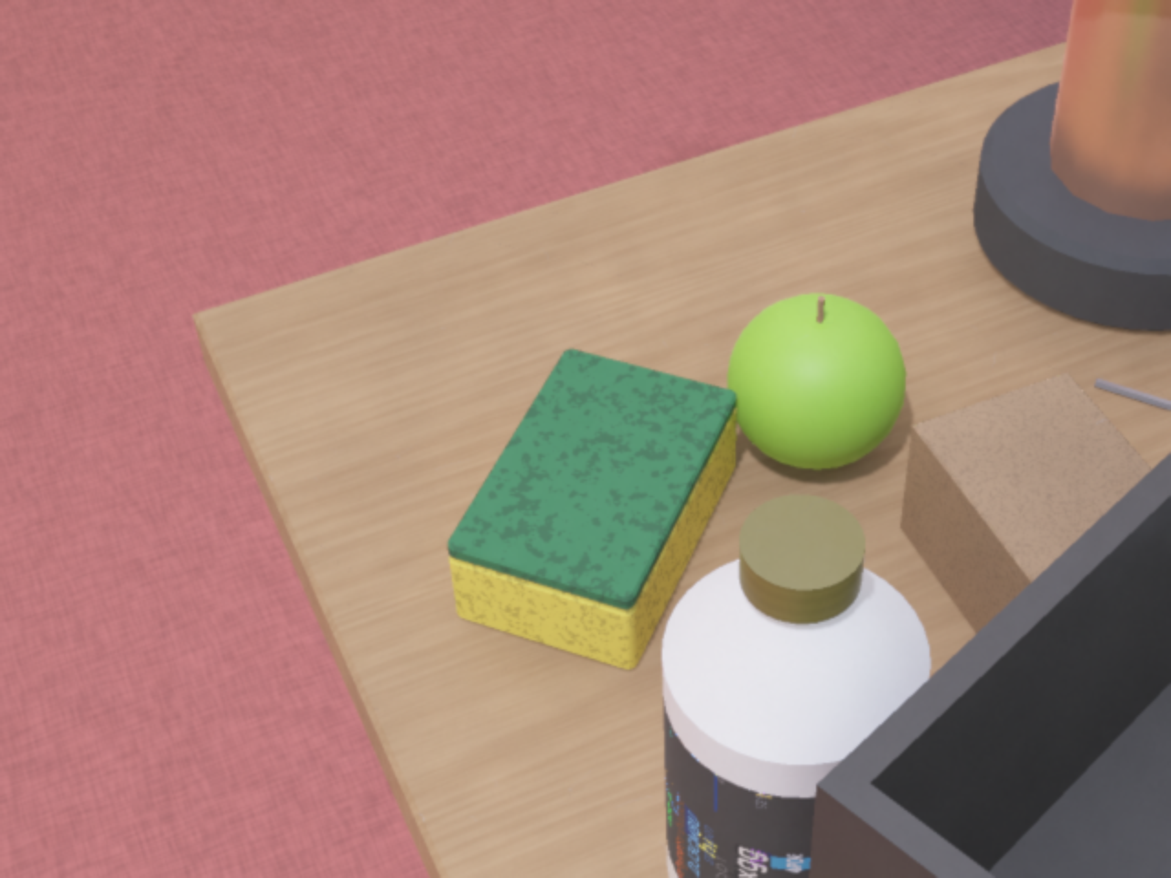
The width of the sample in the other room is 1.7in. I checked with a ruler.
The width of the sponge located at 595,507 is 3in.
